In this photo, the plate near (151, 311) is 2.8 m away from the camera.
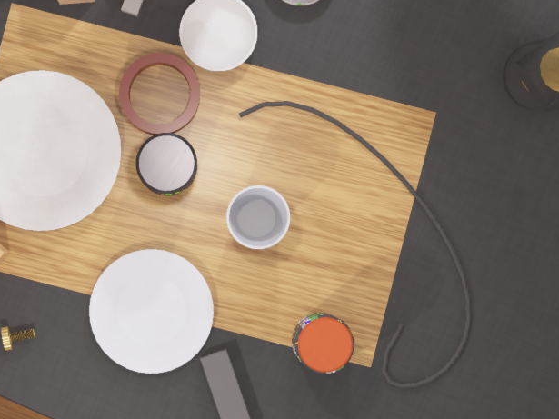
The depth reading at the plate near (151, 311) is 2.8 m.
